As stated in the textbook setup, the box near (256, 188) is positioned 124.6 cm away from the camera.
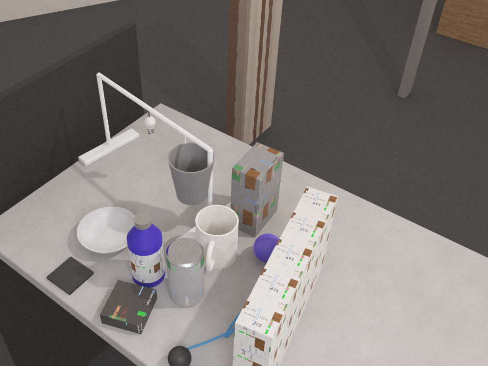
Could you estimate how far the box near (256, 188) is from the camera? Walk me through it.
Distance from the camera = 124.6 cm (your figure)
No estimate is needed, so the answer is 124.6 cm.
